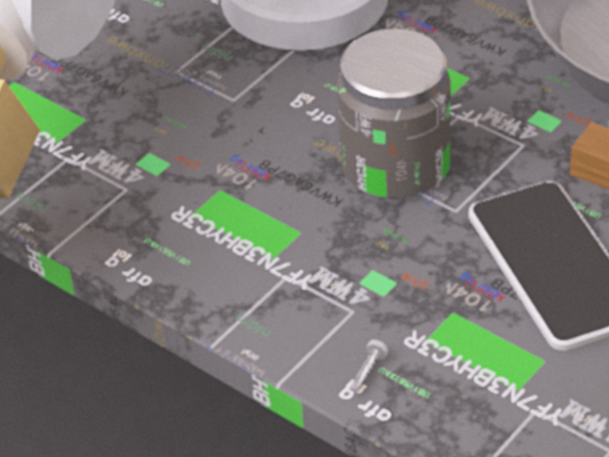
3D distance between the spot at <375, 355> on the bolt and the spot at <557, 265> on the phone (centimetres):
15
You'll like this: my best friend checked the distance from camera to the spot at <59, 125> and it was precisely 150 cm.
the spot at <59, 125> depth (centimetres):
150
